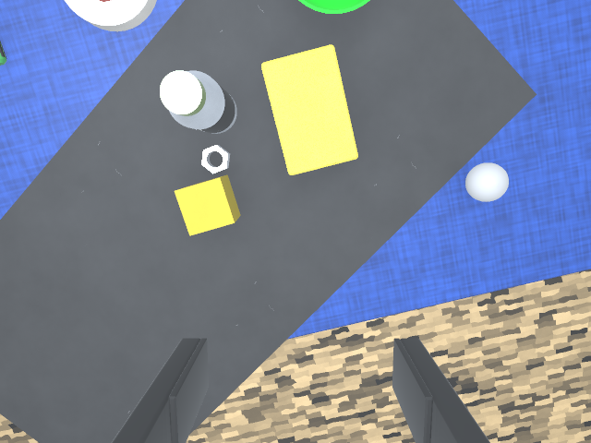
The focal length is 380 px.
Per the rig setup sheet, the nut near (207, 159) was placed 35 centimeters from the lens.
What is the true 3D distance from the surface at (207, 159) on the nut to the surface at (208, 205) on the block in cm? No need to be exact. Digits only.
5
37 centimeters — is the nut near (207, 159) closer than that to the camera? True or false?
True.
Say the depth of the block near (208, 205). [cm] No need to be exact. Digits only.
33
